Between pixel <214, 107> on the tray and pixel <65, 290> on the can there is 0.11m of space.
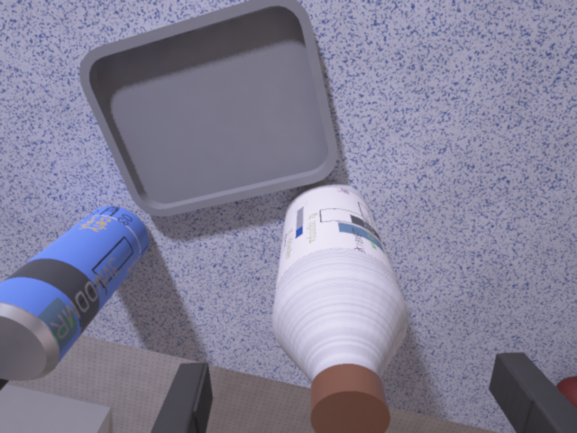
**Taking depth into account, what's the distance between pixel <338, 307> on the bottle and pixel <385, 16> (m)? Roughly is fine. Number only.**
0.14

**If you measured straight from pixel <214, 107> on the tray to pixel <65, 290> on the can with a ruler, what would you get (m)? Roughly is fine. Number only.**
0.11

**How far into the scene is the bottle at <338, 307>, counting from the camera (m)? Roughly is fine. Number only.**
0.12

